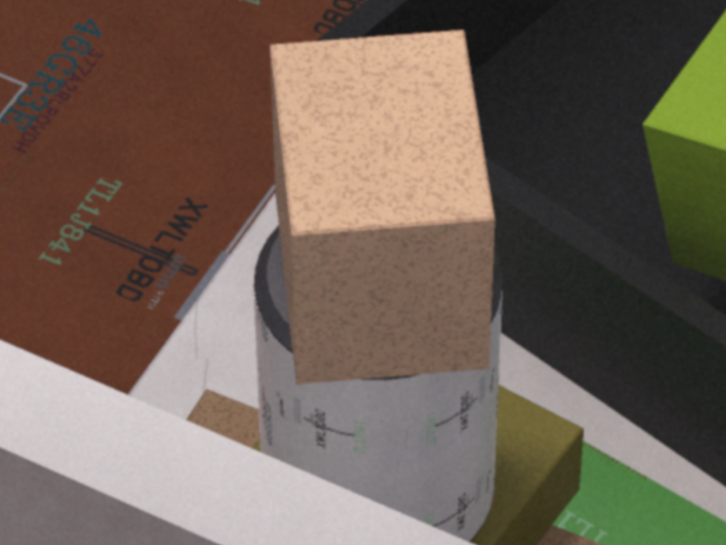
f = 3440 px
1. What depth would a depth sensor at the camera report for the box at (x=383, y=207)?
The box at (x=383, y=207) sits about 94.5 centimeters away.
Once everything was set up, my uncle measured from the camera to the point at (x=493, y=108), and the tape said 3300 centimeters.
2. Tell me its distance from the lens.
About 135.2 centimeters, going by the photo. Is 3300 centimeters a typo?
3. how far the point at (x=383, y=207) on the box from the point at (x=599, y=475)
Roughly 30.8 centimeters in a straight line.
